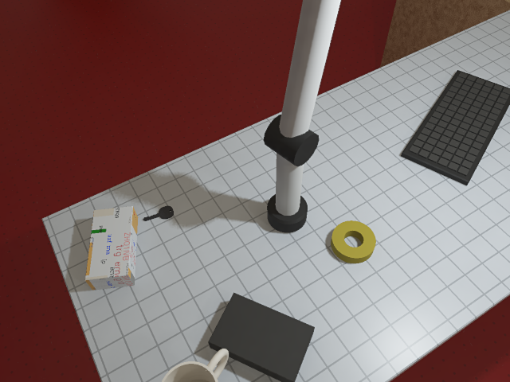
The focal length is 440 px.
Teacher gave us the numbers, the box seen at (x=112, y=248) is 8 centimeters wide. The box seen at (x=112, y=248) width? 8 centimeters
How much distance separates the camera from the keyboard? 96.2 centimeters
